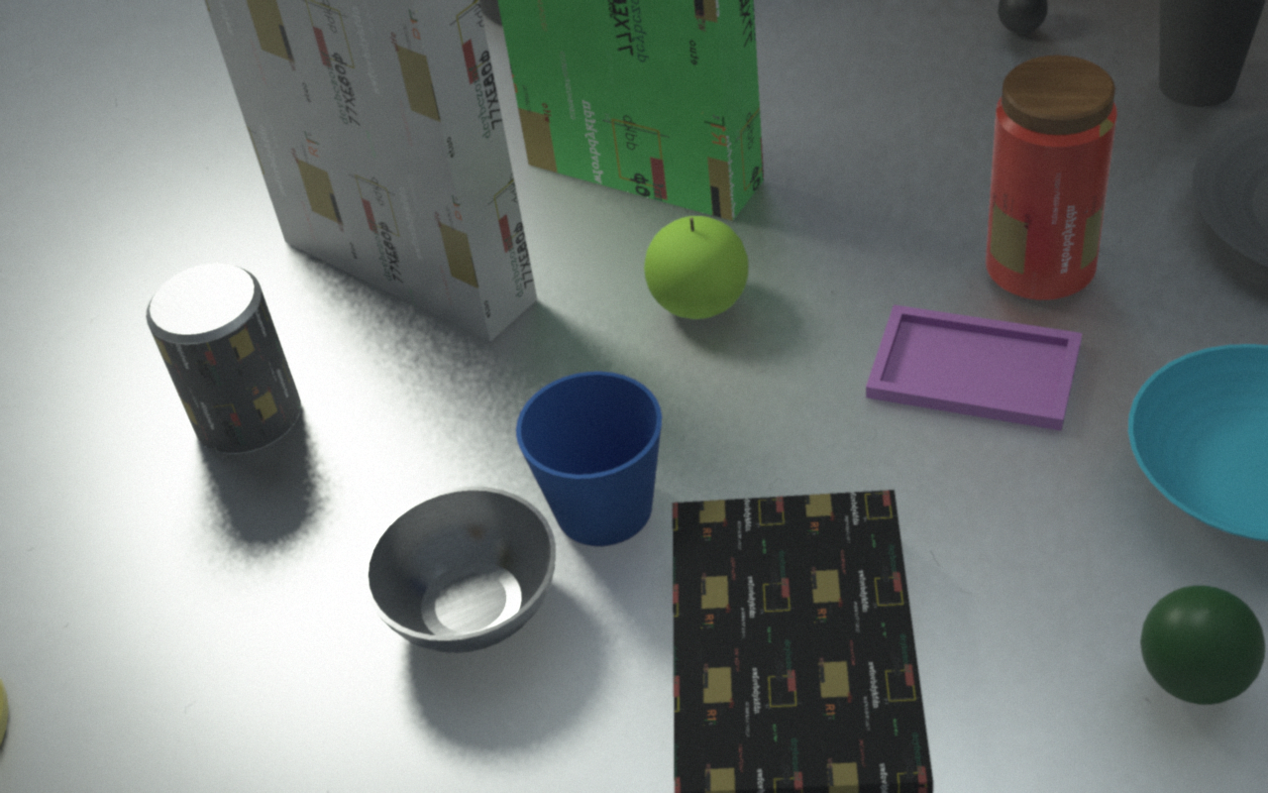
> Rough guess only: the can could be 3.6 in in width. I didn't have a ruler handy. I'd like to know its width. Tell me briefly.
About 2.8 in across.
